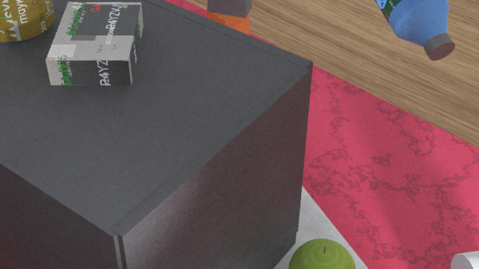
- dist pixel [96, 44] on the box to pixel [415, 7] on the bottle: 13.3 inches
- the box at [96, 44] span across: 3 inches
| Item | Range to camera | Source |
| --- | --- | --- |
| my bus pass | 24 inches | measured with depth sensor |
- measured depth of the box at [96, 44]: 23.7 inches
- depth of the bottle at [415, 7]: 28.5 inches
